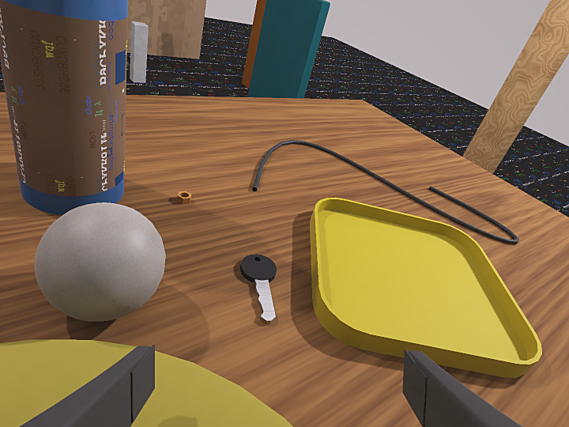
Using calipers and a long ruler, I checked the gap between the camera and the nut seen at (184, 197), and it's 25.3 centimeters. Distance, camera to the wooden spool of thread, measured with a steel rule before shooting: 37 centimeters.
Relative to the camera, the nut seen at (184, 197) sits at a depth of 25.3 centimeters.
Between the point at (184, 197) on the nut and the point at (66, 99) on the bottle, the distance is 9.2 centimeters.
